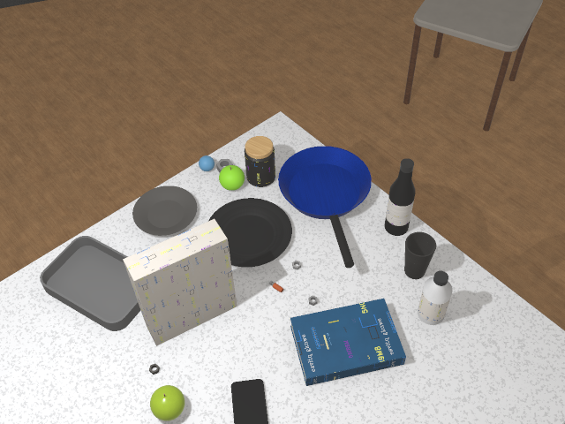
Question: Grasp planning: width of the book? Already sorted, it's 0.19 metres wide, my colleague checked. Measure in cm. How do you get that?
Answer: Physical size = 19.0 cm (given)
So the width is 19.0 cm.
